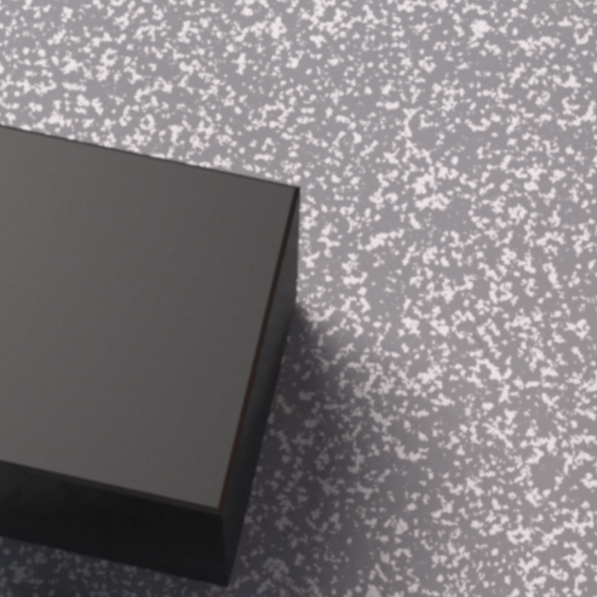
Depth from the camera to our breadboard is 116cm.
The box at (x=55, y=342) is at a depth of 32cm.
